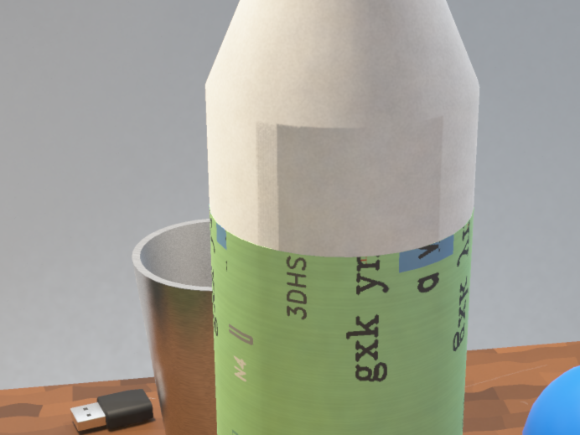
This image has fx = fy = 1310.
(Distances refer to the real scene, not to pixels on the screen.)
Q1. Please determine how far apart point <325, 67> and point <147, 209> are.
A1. About 209.4 centimetres apart.

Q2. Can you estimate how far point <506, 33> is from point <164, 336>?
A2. Straight line: 311.8 centimetres.

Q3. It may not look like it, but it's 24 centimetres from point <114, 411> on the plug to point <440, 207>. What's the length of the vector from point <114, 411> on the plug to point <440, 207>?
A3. Straight line: 24 centimetres.

